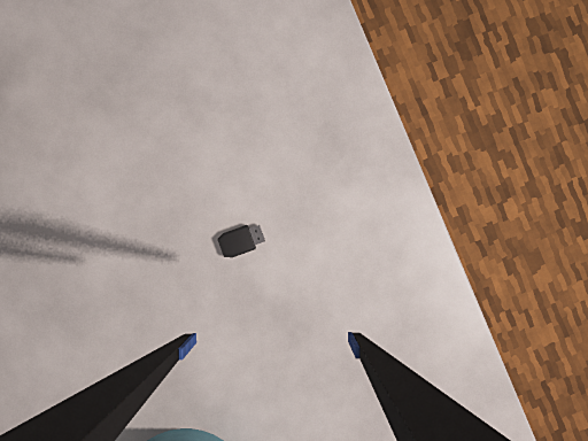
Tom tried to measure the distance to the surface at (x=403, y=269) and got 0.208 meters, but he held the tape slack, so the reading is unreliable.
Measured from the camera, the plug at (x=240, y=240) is 0.258 meters away.
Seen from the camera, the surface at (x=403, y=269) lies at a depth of 0.273 meters.
